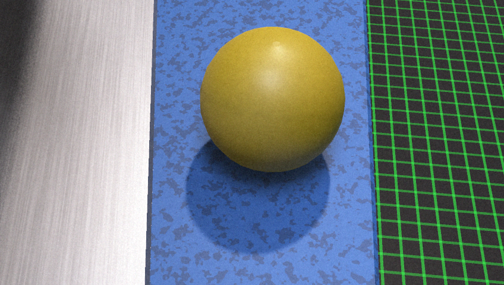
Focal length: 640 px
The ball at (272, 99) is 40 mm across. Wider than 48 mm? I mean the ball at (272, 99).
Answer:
no
